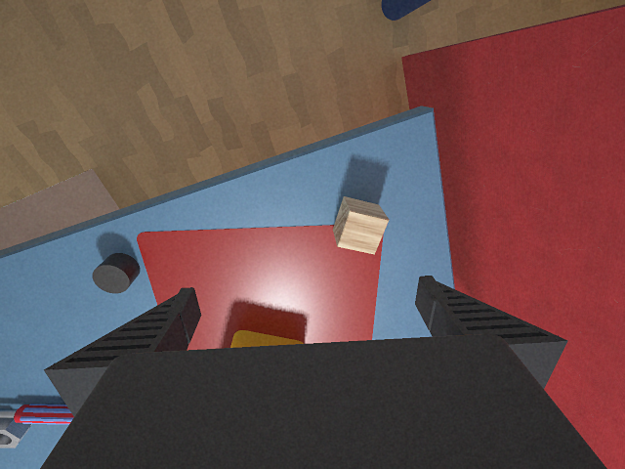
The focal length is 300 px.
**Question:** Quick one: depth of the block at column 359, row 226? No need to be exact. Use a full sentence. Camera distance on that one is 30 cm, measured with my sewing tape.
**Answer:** The distance from the camera to the block at column 359, row 226 is 30 cm.

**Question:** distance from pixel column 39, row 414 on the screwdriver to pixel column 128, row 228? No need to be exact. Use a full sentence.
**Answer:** Measured in 3D, the distance from pixel column 39, row 414 on the screwdriver to pixel column 128, row 228 is 35 cm.

